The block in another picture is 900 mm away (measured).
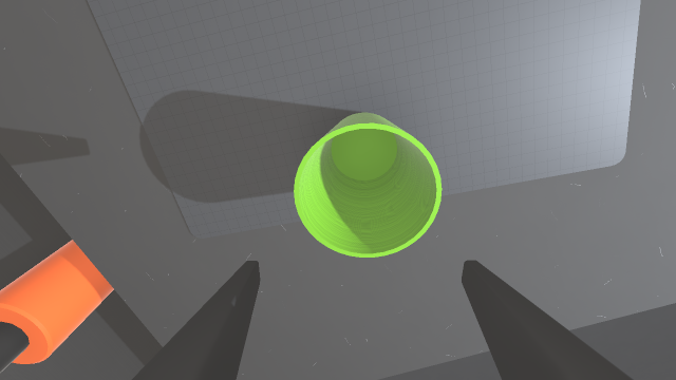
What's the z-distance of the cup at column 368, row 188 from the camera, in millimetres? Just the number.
293

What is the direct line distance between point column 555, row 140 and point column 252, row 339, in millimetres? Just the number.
364

